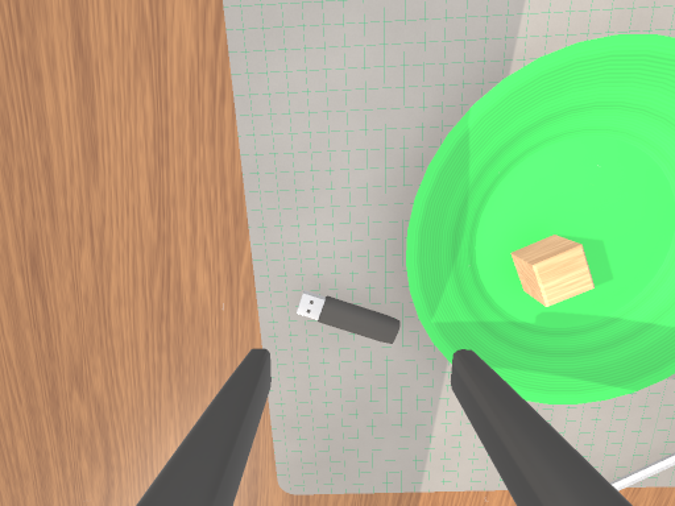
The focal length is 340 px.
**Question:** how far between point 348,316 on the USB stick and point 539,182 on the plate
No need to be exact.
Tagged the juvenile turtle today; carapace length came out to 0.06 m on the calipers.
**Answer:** Just about 0.11 m.

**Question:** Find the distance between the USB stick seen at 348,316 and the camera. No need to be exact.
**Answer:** I'd say 0.17 m.

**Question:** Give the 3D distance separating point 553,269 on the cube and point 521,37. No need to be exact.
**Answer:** I get 0.1 m.

